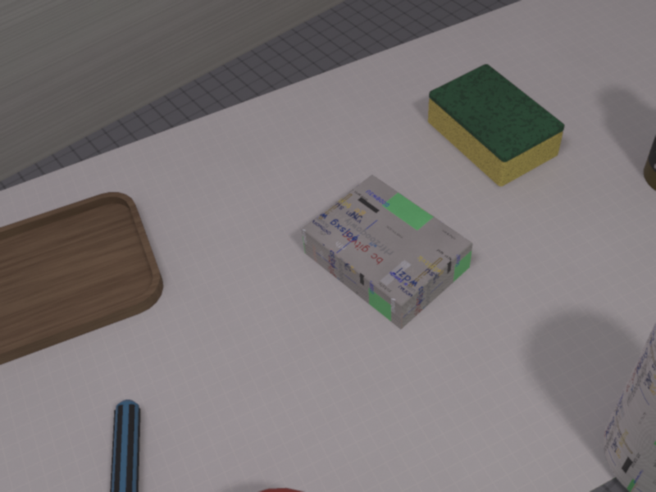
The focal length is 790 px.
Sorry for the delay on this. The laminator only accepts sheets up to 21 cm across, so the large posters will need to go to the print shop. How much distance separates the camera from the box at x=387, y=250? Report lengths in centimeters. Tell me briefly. About 51.4 cm from the camera.
